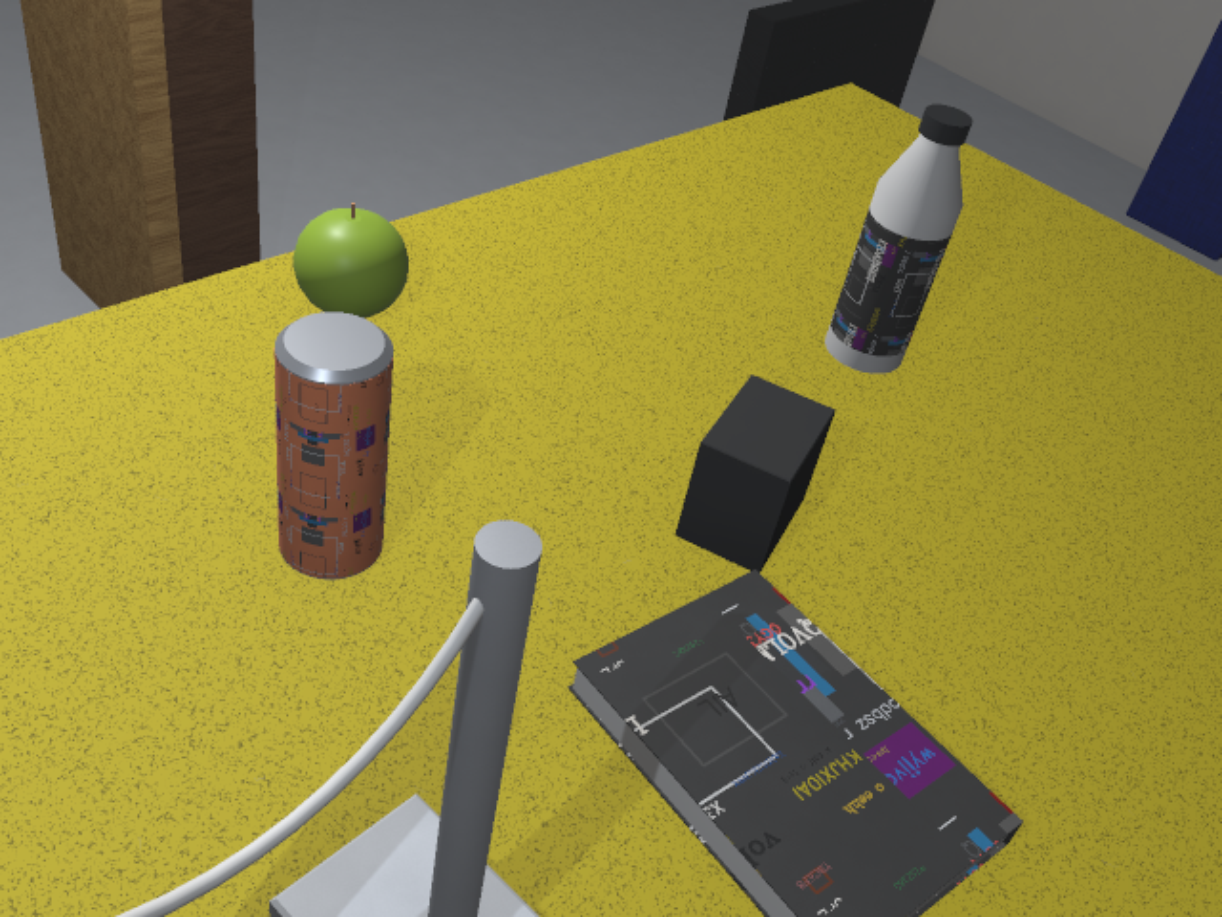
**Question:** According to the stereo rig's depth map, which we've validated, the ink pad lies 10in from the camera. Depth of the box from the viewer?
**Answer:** 25in

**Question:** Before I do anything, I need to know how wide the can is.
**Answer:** 2in

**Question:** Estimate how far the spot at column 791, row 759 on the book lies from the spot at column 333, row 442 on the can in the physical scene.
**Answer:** 10.1in

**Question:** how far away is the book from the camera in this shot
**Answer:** 21.9in

